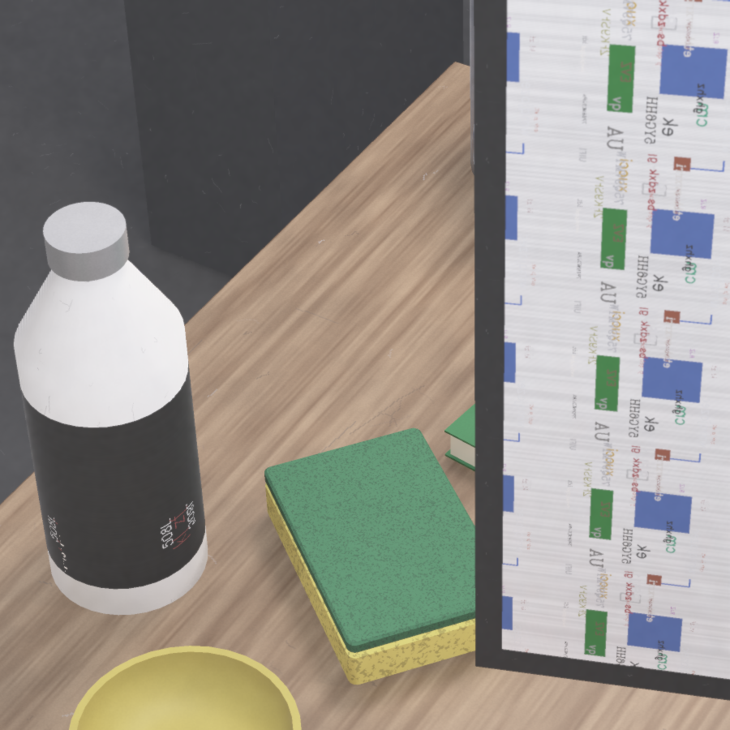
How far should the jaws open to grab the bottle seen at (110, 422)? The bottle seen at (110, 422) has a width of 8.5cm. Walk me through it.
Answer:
Real span = 8.5 cm, as given
No estimate is needed, so the answer is 8.5 cm.
